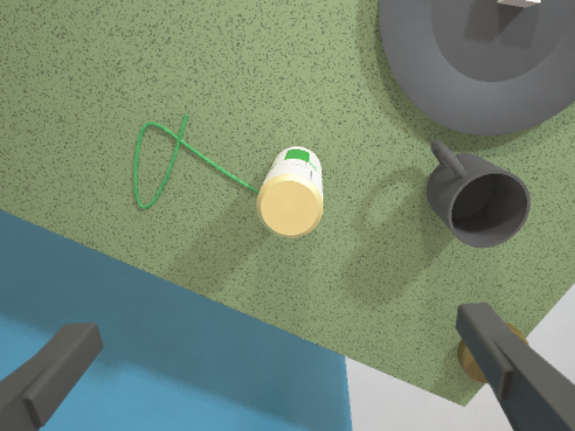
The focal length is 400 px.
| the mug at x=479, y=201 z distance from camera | 43.2 cm |
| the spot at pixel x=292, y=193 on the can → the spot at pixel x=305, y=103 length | 14.6 cm |
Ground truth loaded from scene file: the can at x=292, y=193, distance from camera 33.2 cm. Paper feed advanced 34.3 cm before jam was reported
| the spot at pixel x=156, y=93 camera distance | 45.7 cm |
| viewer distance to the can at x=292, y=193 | 33.2 cm |
